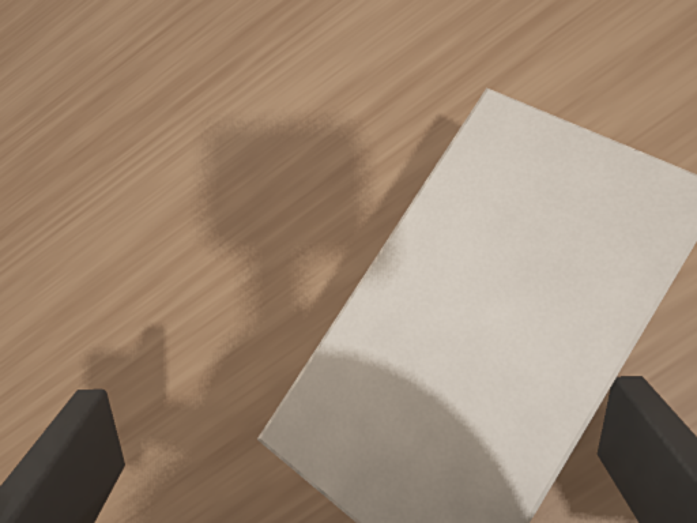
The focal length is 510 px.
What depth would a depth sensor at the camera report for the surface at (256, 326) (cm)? 15 cm
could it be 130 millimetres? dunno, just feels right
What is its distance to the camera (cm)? 15 cm
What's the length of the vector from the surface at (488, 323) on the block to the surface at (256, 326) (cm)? 7.6 cm
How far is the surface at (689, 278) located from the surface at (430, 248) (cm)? 6.9 cm
